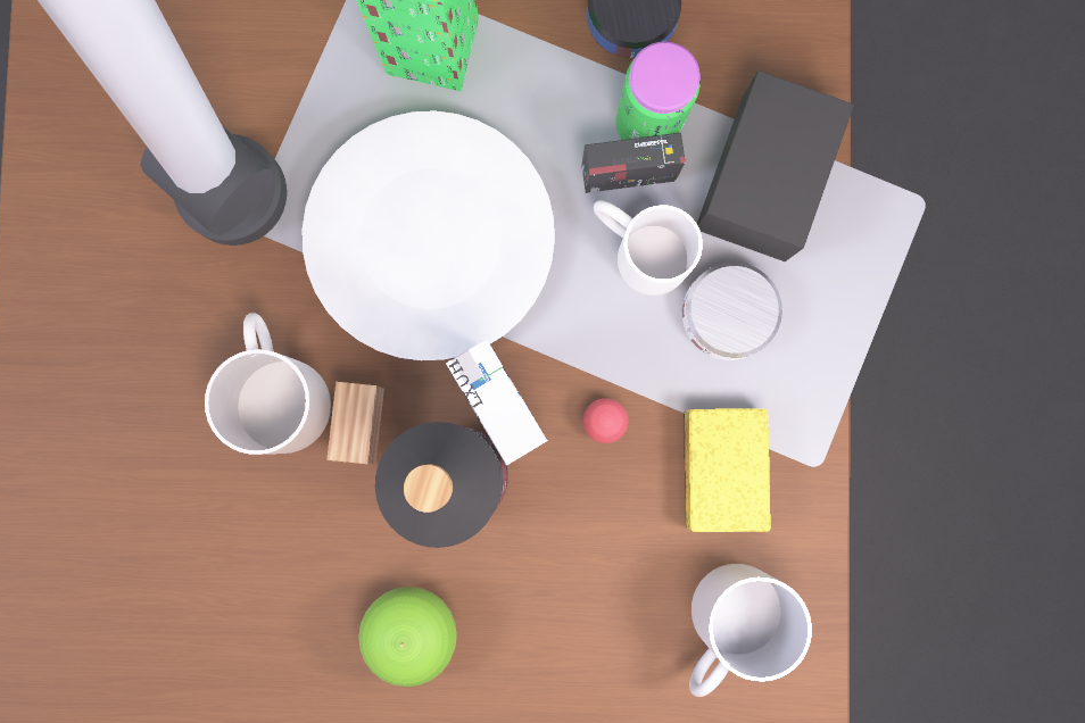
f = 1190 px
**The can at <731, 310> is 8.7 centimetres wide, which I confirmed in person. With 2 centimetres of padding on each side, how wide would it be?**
12.7 centimetres

